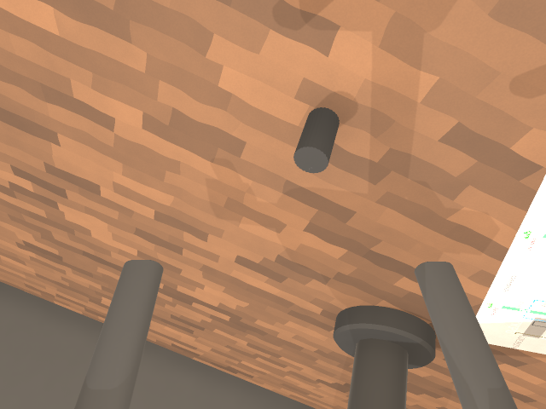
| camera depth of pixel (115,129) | 25 cm |
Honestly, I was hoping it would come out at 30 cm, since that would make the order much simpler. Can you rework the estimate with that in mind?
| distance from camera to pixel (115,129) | 25 cm |
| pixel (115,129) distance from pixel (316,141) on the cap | 14.5 cm |
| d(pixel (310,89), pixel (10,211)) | 36.1 cm |
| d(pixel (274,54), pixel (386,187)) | 9.9 cm |
